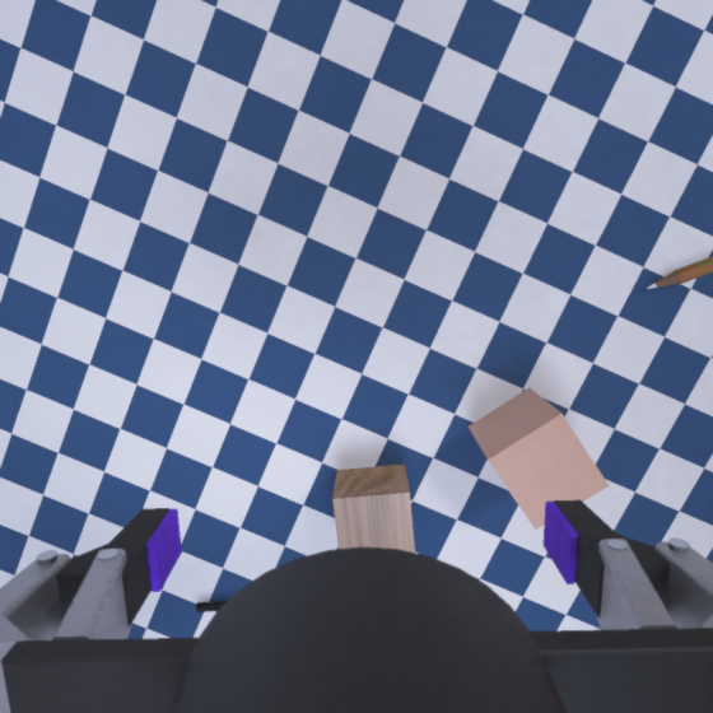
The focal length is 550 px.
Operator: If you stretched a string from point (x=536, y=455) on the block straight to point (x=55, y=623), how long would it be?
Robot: 20.8 cm.
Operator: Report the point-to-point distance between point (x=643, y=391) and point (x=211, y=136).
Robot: 27.9 cm.
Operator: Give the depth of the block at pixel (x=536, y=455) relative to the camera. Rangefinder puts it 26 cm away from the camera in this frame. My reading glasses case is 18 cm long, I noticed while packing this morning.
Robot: 26 cm.
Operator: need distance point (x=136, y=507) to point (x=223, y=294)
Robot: 13.9 cm.
